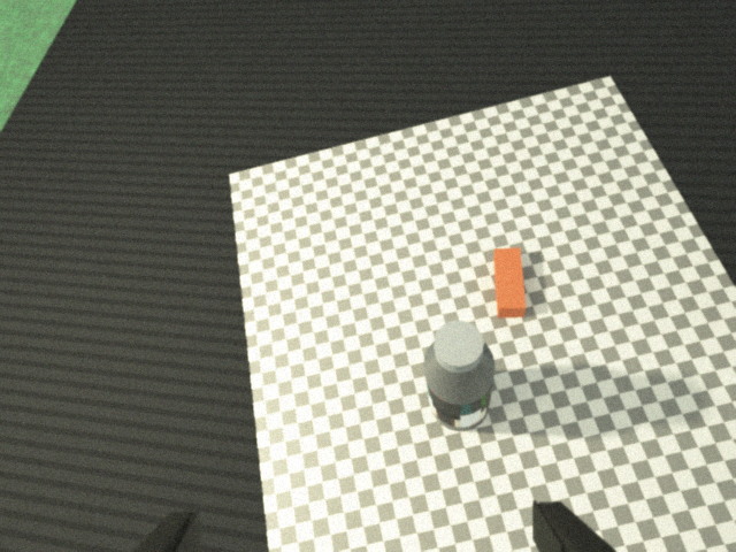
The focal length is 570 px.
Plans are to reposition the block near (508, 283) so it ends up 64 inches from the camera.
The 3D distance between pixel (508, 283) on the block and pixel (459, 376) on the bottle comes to 6 inches.
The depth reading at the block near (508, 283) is 19.2 inches.
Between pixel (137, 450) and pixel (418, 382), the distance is 9.6 inches.
